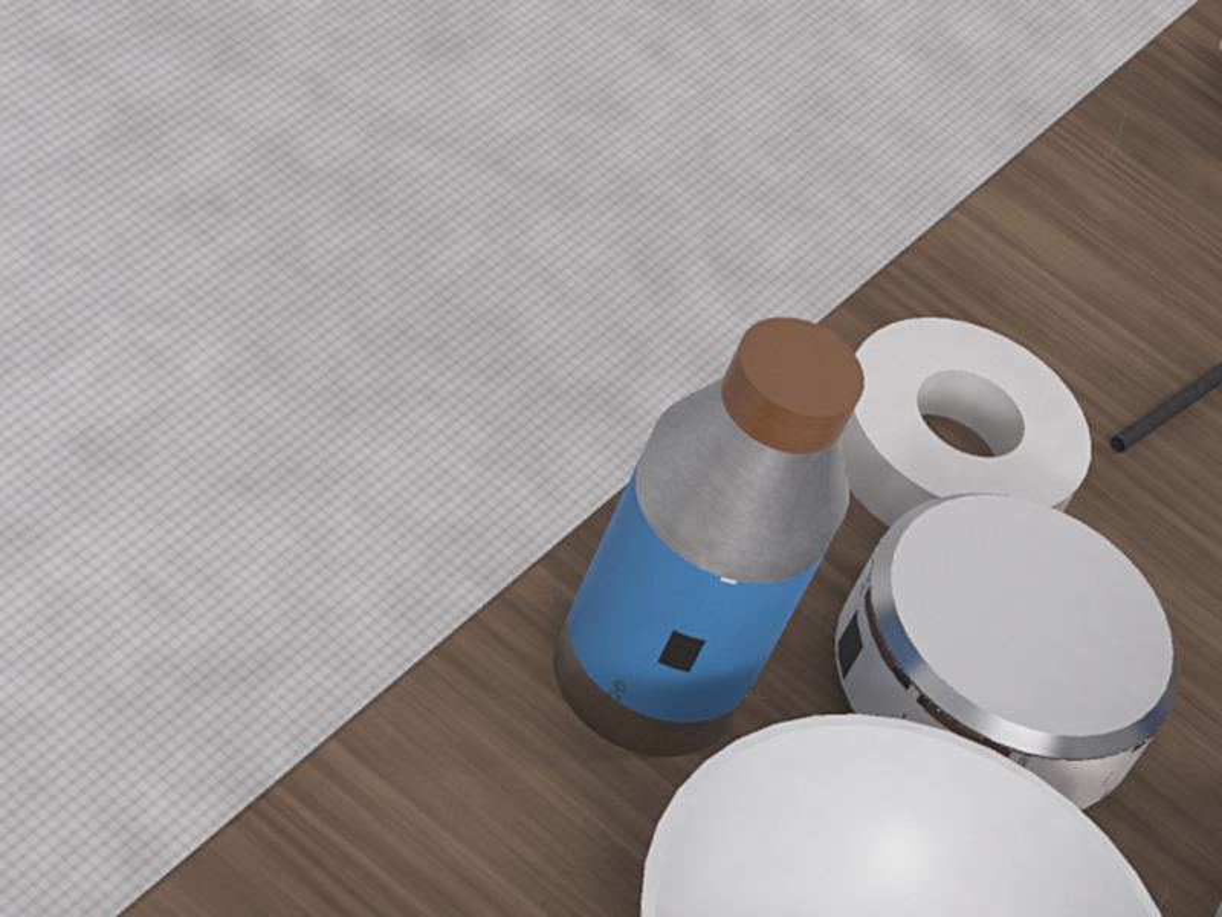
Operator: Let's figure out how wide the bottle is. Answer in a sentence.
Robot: The span of the bottle from edge to edge is 1.9 inches.
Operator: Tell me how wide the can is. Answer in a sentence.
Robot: The can measures 3.3 inches across.
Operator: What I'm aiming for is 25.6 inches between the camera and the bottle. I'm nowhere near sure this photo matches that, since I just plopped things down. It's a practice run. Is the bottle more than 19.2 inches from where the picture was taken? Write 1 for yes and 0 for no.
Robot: 1
